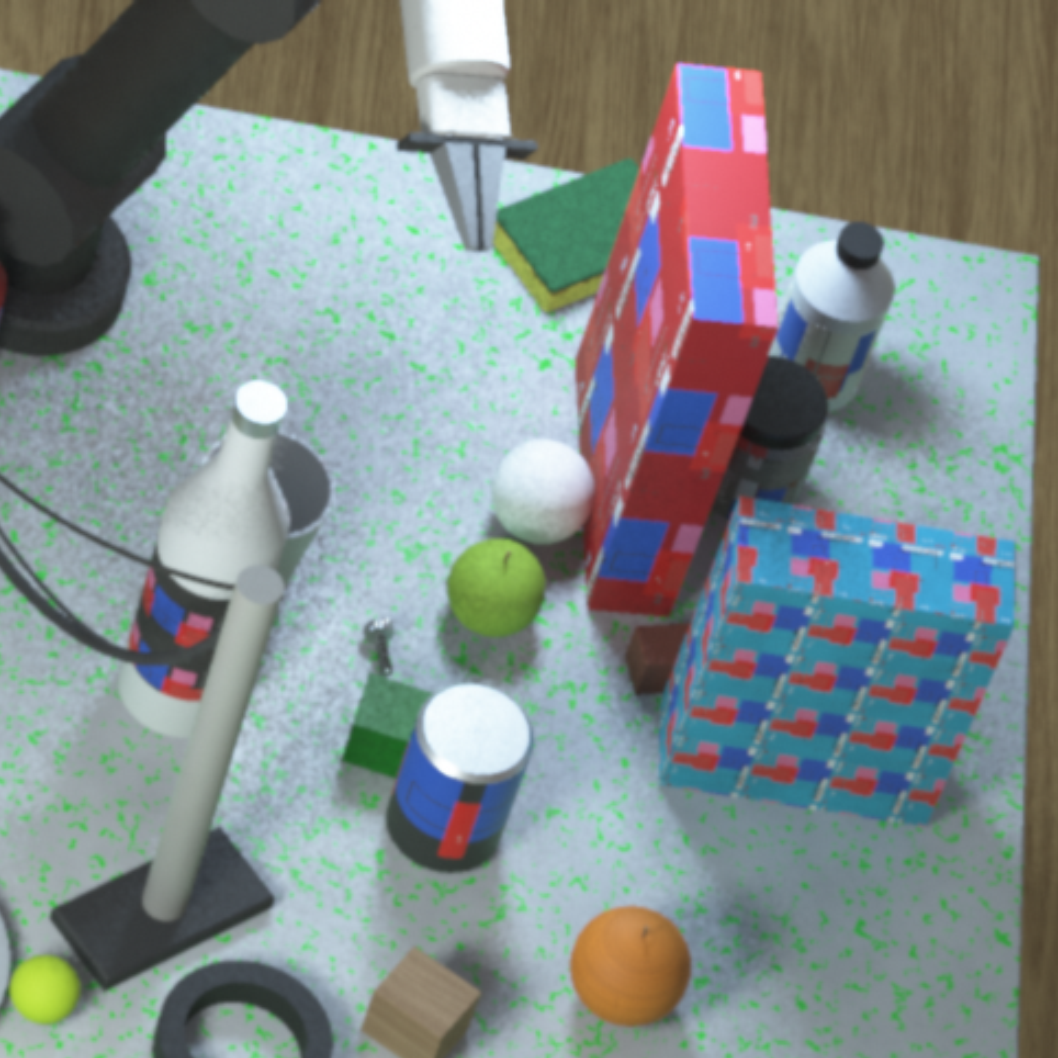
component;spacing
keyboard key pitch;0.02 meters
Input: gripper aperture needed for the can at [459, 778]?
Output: about 0.07 meters
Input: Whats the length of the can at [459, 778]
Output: about 0.12 meters
